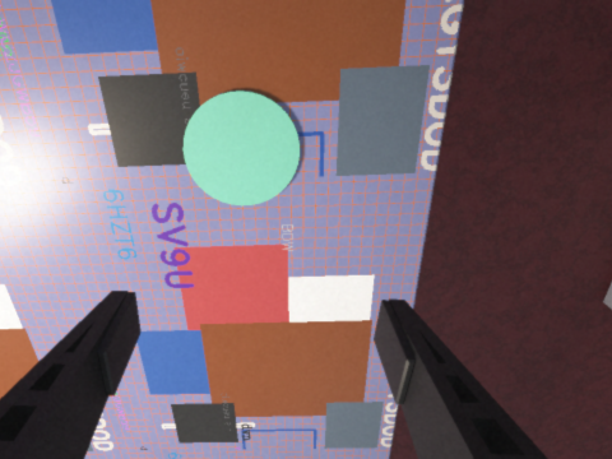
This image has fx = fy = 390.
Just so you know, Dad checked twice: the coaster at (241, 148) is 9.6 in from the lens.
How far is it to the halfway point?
Going by the figure you gave, it's 4.8 in.

